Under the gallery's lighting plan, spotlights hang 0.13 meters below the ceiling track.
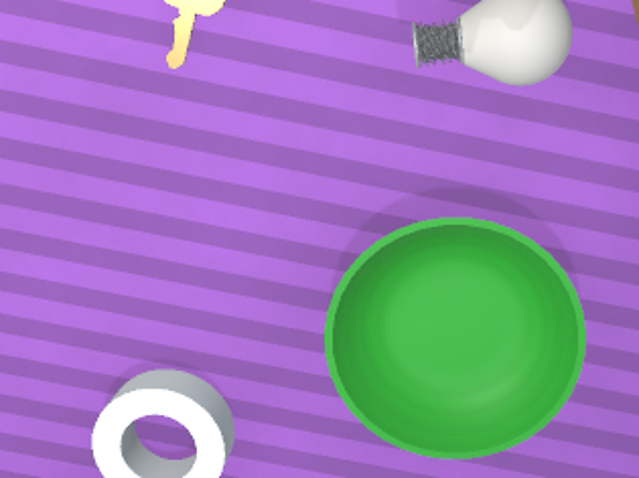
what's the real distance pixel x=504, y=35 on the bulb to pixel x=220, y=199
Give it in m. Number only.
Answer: 0.13
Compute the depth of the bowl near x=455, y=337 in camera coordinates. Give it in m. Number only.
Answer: 0.36
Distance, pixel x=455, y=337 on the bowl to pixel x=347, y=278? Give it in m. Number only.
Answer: 0.06
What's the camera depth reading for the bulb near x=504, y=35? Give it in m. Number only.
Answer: 0.3
